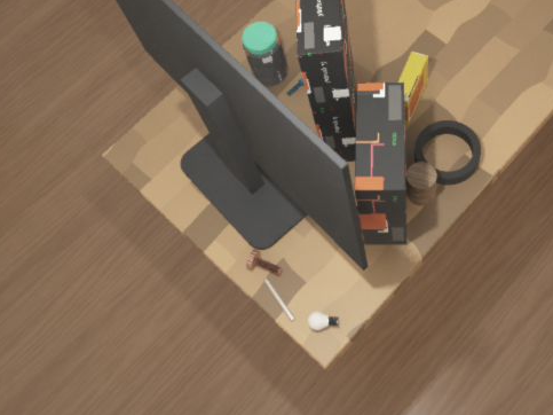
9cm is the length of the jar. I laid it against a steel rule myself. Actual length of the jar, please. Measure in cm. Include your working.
Real size ~ 9.0 cm (as stated)
No estimate is needed, so the answer is 9.0 cm.
